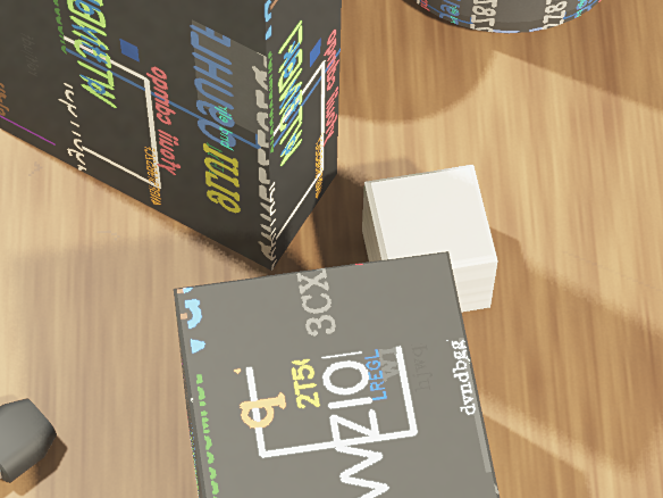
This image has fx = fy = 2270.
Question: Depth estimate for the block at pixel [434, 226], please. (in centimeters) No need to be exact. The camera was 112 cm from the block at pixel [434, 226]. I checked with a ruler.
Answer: 112 cm

